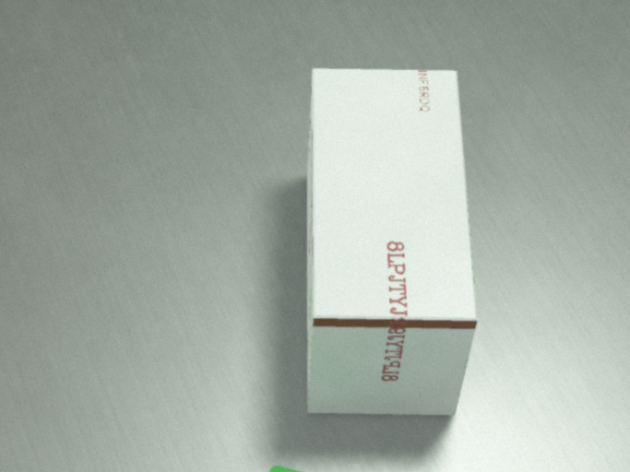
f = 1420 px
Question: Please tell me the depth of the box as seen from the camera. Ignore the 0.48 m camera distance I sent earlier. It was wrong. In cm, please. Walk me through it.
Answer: Real size ≈ 6.4 cm
Endpoints: (307, 241), (470, 241)
Apparent size = 470 − 307 = 163 px
Depth = focal length × real size ÷ apparent size = 1420 × 6.4 ÷ 163 = 55.8 cm
